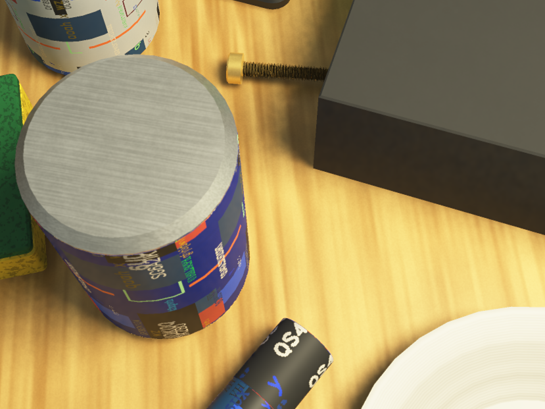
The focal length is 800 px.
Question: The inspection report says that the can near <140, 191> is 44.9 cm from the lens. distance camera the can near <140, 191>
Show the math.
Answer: Distance = 44.9 cm, as given
There's nothing to calculate: the depth is 44.9 cm.
